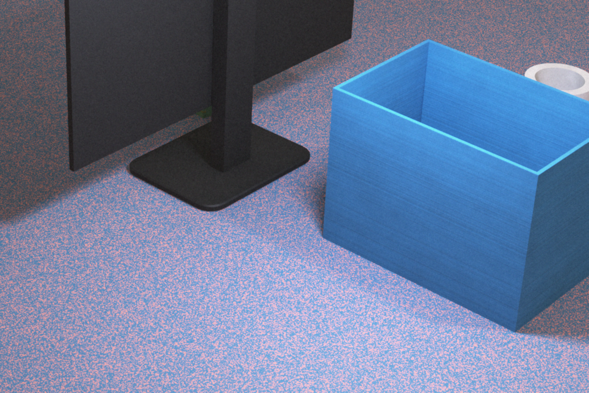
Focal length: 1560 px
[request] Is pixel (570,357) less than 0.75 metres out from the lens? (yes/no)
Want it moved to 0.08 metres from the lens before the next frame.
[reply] no
